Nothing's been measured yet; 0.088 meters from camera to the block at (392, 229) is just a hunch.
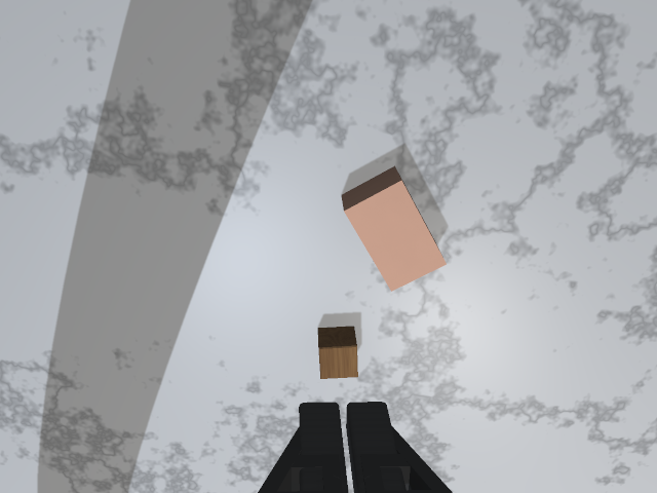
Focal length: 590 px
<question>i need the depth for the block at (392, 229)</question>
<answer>0.384 meters, roughly.</answer>
